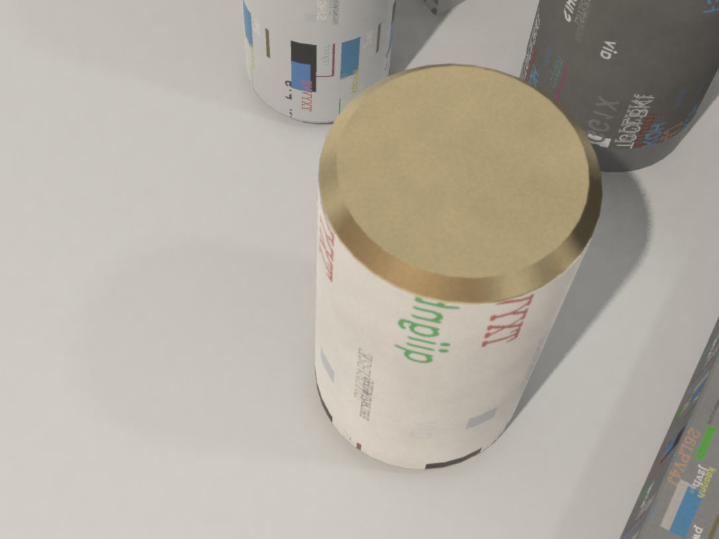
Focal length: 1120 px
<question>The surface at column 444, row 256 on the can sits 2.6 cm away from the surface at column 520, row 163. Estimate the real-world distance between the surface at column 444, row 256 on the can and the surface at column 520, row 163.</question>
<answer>The answer is 2.6 cm.</answer>
